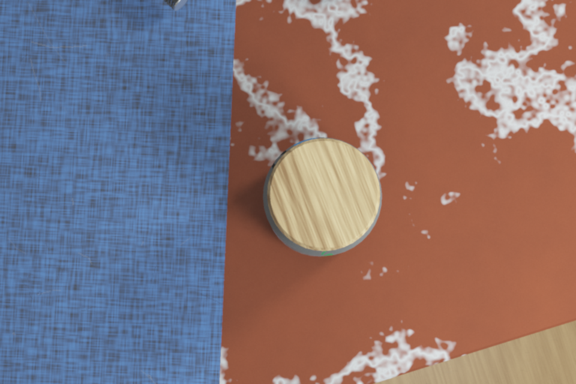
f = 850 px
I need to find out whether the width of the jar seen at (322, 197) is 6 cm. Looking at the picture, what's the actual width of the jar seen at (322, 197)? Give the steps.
Distance: about 55.8 cm
Endpoints: (269, 223), (375, 170)
Apparent size = sqrt((375 - 269)^2 + (223 - 170)^2) = 119 px
Real size = distance * apparent size / focal length = 55.8 * 119 / 850 = 7.8 cm
